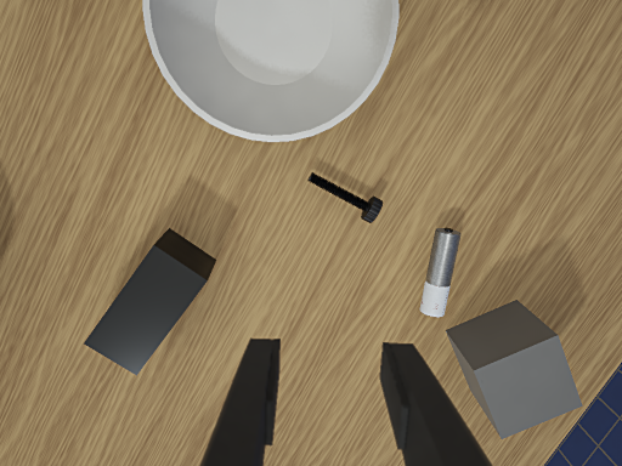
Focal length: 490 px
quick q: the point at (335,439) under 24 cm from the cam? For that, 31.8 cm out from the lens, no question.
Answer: no
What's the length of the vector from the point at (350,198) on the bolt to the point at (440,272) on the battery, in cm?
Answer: Straight line: 6.6 cm.
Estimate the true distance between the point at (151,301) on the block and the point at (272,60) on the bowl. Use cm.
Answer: It comes to 13.9 cm.
